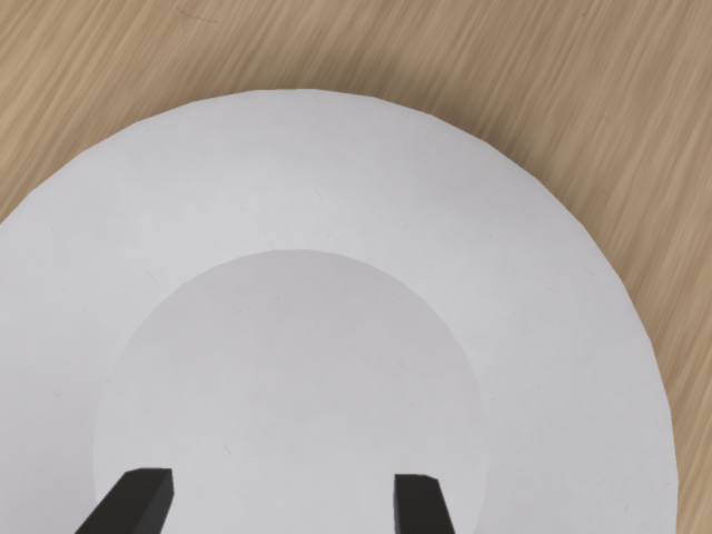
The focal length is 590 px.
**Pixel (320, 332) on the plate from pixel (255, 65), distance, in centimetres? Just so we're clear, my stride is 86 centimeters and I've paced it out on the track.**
8.7 cm

